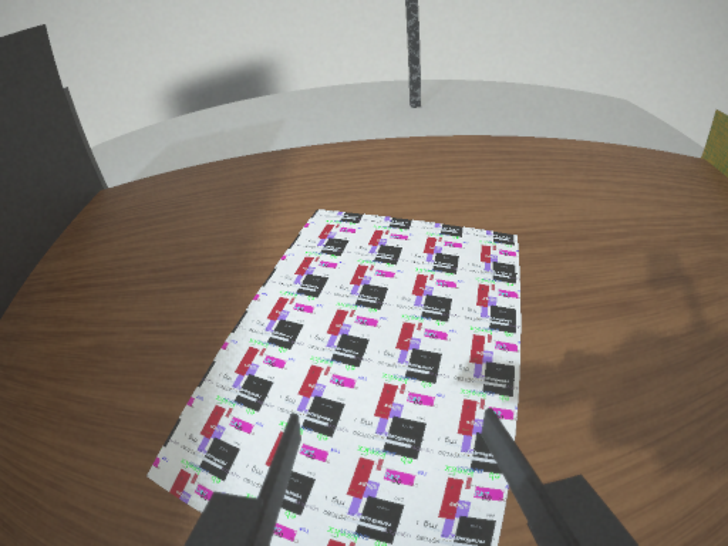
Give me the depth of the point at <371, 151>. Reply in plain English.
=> That's 18 inches.
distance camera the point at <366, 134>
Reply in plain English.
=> I'd say 96 inches.
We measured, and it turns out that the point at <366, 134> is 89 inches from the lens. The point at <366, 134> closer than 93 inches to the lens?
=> Yes
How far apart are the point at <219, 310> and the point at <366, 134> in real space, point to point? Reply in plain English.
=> 89 inches
